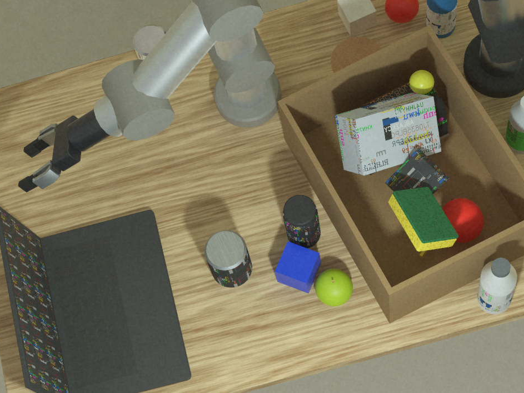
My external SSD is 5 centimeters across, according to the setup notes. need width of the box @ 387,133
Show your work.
Depth ≈ 237.3 cm
Opposite edges: (379, 102), (398, 165)
Size in the image = √((398 - 379)² + (165 - 102)²) = 66 px
Focal length ≈ 1380 px
True size = depth · size in the image / focal length = 237.3 · 66 / 1380 = 11.3 cm
